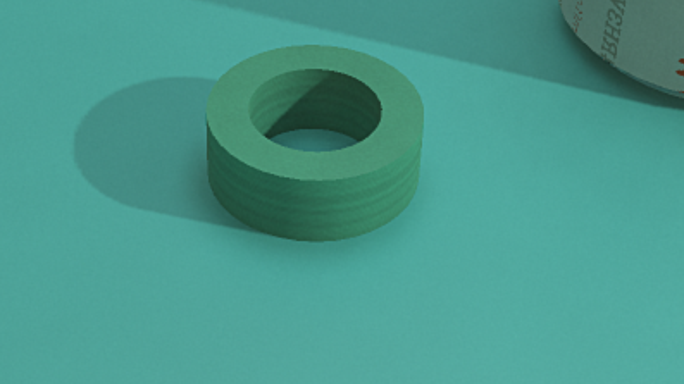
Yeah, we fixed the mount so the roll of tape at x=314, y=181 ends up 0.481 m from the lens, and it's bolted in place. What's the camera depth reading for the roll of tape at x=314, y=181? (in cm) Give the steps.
Depth = 48.1 cm (from the question)
Answer: 48.1 cm
